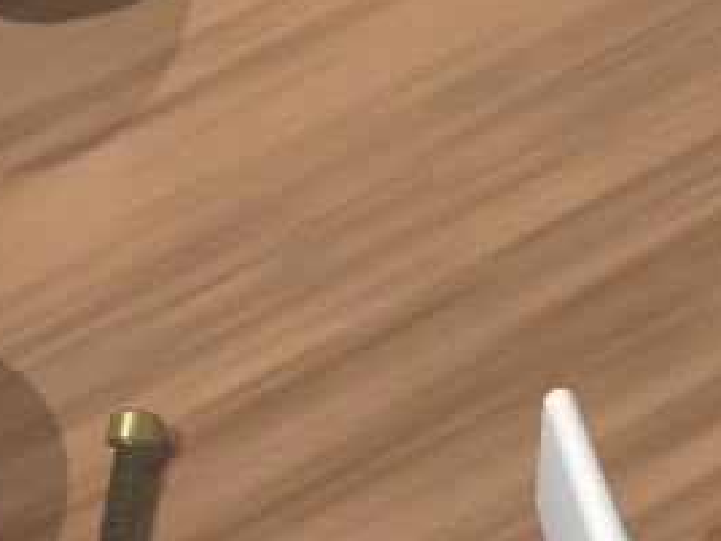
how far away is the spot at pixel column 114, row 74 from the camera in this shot 0.229 meters
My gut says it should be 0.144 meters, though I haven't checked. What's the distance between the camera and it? 0.229 meters
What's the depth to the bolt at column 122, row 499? 0.181 meters
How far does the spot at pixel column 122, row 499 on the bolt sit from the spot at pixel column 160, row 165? 0.068 meters
